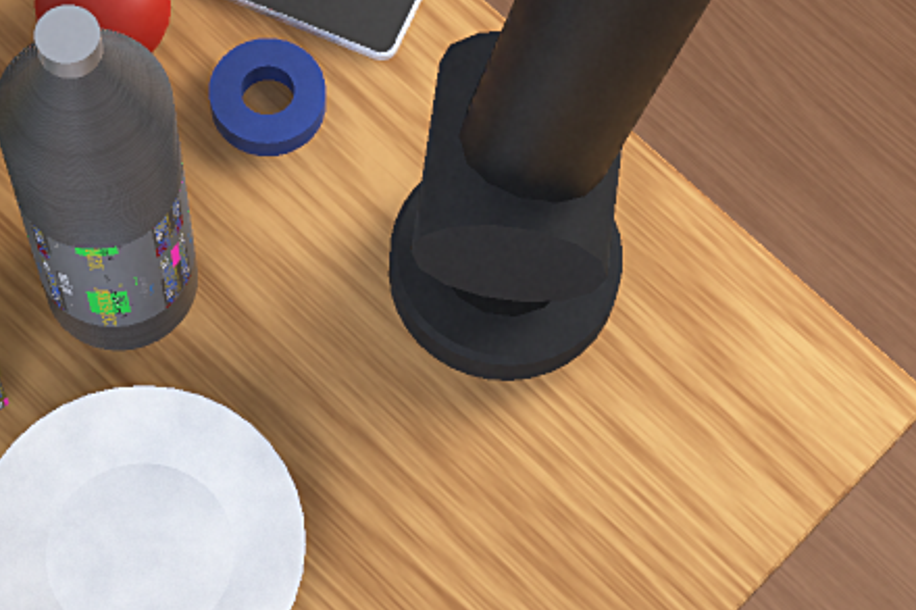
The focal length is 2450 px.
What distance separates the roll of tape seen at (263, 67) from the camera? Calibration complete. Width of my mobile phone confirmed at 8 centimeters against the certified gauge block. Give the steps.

True size ≈ 6.7 cm
Edges: (211, 96), (325, 96)
Size in pixels = 325 − 211 = 114 px
Depth = focal length × true size ÷ size in pixels = 2450 × 6.7 ÷ 114 = 144.0 cm
